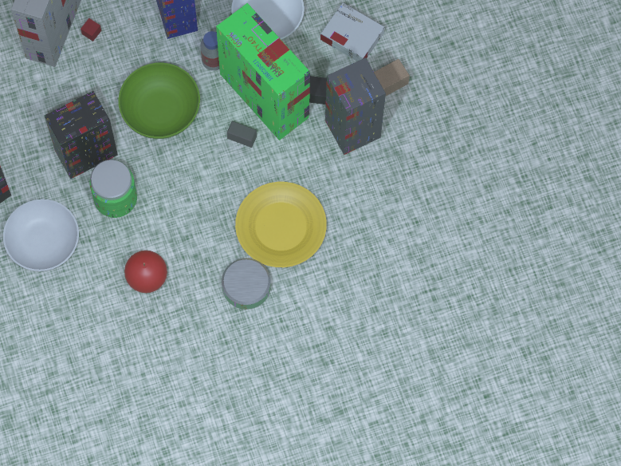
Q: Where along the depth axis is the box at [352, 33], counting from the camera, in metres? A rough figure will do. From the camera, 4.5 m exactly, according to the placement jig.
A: 4.5 m
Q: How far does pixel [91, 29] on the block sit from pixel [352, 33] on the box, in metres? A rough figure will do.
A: 0.6 m
